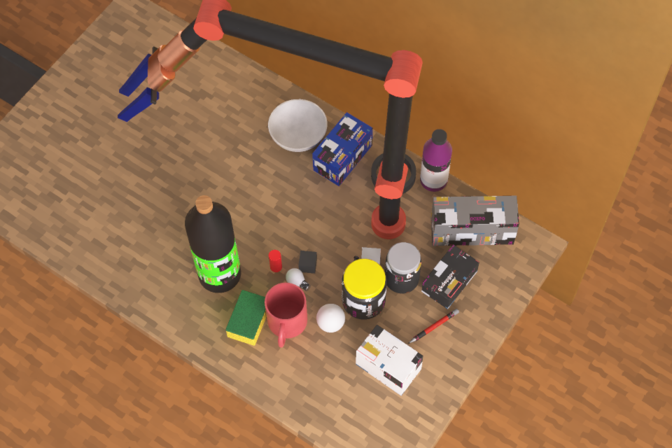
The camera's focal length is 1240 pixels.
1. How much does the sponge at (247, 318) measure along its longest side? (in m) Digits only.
0.1
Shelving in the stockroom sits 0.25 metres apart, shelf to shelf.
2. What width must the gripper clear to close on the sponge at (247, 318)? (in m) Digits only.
0.06
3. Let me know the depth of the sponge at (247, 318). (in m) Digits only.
2.44
